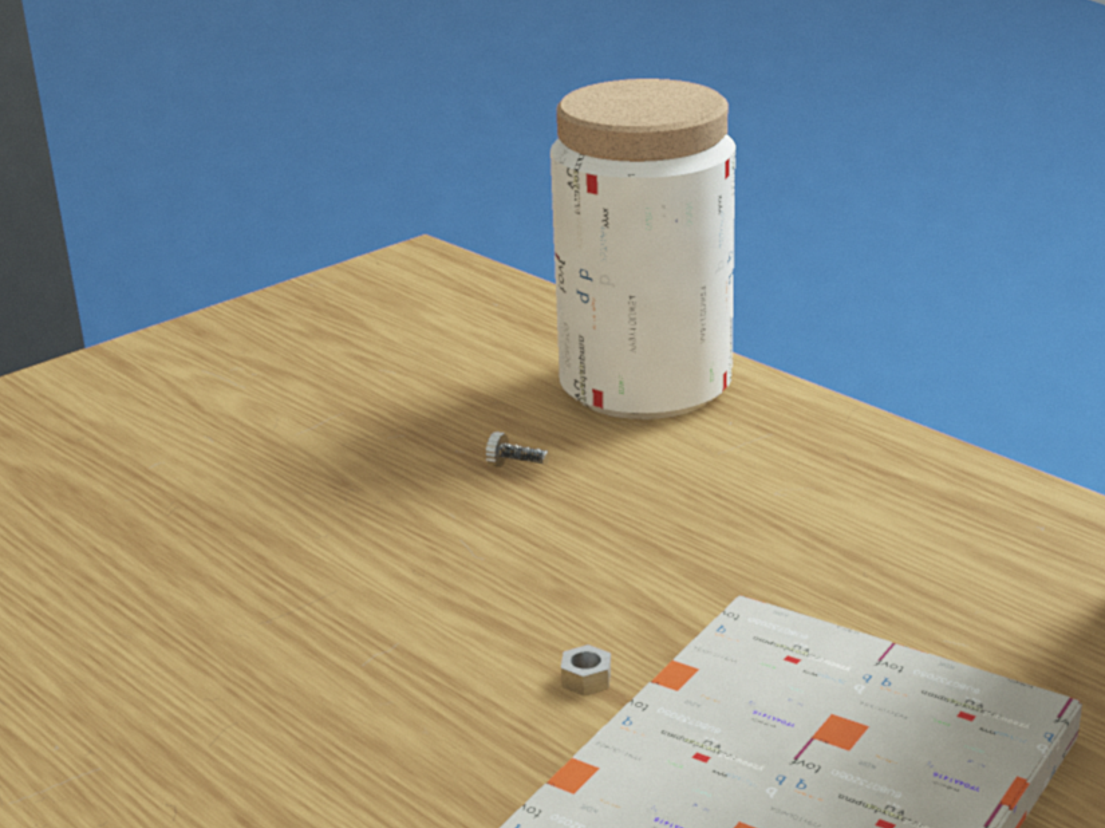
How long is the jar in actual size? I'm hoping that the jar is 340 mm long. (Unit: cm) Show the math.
Depth ≈ 75.0 cm
Endpoints: (642, 79), (642, 418)
Span in the image = 418 − 79 = 339 px
Focal length ≈ 1730 px
True span = depth × span in the image ÷ focal length = 75.0 × 339 ÷ 1730 = 14.7 cm
